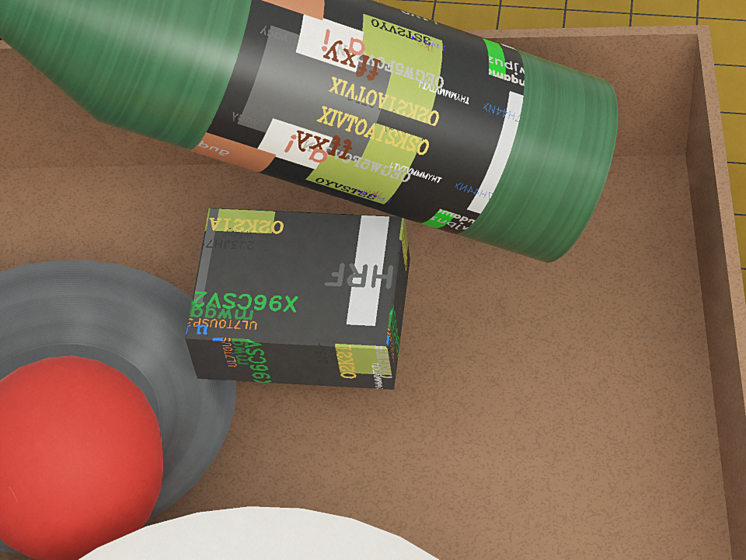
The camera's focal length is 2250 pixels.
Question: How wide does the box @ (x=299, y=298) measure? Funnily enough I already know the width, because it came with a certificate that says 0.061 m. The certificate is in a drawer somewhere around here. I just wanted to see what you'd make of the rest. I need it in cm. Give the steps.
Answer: Physical size ≈ 6.1 cm (given)
No estimate is needed, so the answer is 6.1 cm.
